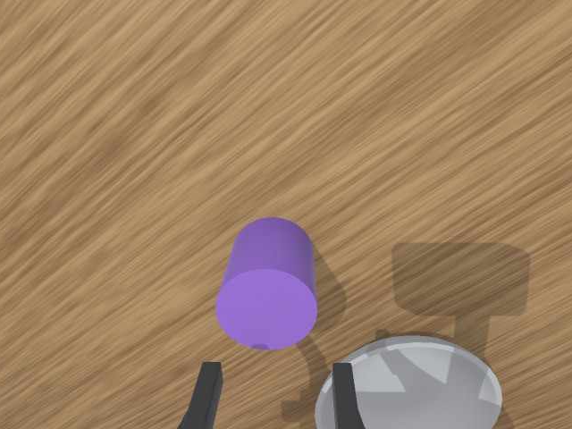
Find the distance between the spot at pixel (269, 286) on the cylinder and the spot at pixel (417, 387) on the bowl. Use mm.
137 millimetres

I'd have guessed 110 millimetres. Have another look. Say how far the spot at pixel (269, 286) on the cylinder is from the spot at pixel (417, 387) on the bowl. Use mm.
137 millimetres

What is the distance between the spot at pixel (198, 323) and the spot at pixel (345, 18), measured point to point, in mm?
168 millimetres

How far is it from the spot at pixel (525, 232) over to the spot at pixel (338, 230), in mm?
92 millimetres

